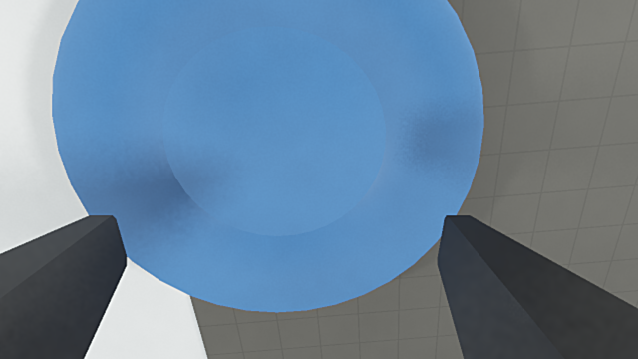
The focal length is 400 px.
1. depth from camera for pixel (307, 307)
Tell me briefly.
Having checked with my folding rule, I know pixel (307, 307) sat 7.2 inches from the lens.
Pixel (307, 307) has a depth from the camera of 7.2 inches.
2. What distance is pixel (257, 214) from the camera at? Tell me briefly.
The z-distance from the camera to pixel (257, 214) is 6.8 inches.
